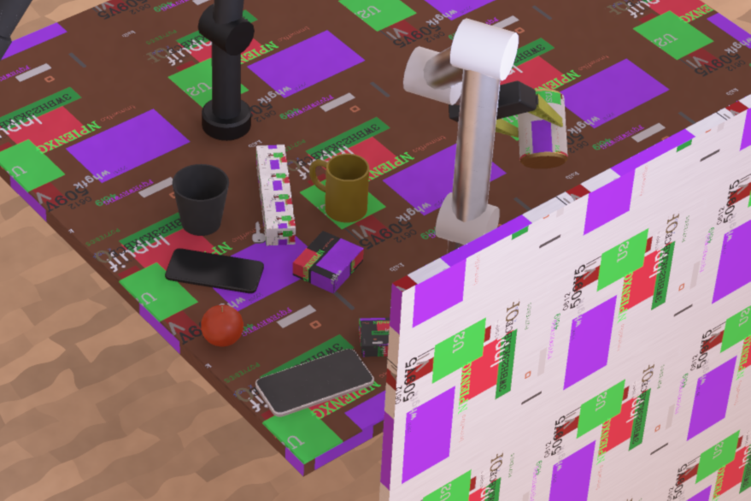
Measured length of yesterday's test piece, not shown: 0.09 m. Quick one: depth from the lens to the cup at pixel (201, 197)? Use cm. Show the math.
Actual size ≈ 11.1 cm
Edges: (200, 164), (200, 235)
Size in the image = 235 - 164 = 71 px
Focal length ≈ 2350 px
Distance = focal length × actual size / size in the image = 2350 × 11.1 / 71 = 367.4 cm
